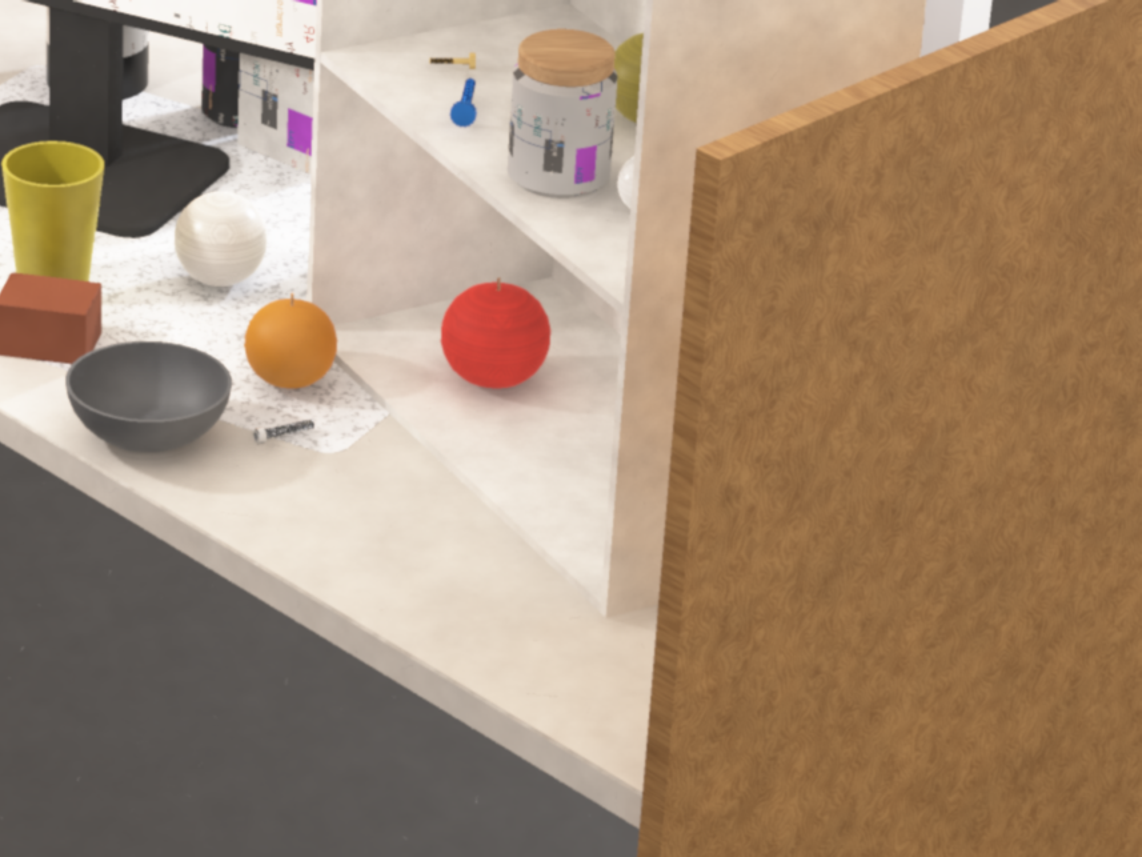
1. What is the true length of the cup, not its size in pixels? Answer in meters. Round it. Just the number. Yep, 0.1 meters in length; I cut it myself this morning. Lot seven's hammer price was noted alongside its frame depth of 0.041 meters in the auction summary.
0.1
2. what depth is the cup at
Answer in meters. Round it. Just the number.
3.2
